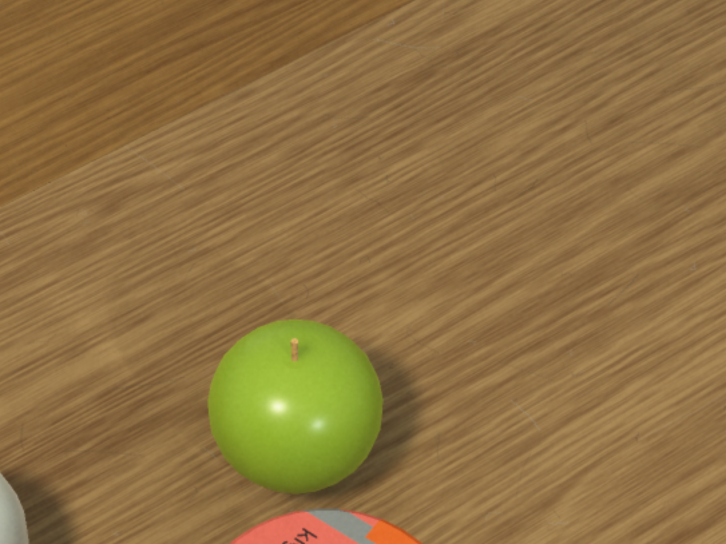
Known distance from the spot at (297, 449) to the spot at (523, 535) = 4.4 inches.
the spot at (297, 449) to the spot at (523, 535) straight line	4.4 inches
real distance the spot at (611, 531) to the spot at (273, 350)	6.7 inches
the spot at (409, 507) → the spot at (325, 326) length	3.5 inches
